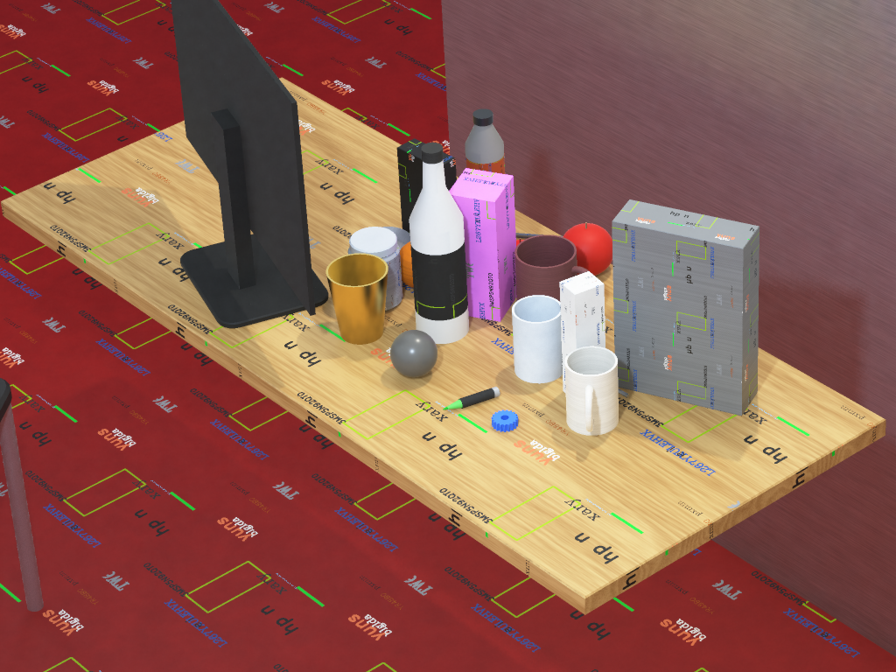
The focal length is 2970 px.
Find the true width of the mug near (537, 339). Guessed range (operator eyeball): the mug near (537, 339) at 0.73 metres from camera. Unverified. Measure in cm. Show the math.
Depth ≈ 410.1 cm
Endpoints: (512, 339), (561, 338)
Size in the image = √((561 − 512)² + (339 − 338)²) = 49 px
Physical size = depth × size in the image ÷ focal length = 410.1 × 49 ÷ 2970 = 6.8 cm
